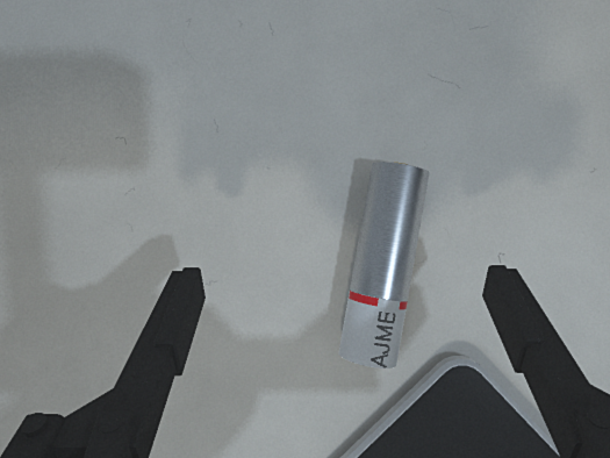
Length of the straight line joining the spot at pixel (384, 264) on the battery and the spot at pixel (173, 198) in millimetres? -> approximately 85 mm
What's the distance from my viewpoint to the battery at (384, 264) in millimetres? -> approximately 163 mm
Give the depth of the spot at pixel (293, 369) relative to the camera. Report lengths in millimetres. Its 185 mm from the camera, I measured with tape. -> 185 mm
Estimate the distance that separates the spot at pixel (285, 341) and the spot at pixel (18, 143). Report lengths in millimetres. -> approximately 129 mm
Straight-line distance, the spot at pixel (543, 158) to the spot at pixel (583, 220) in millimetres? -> approximately 28 mm
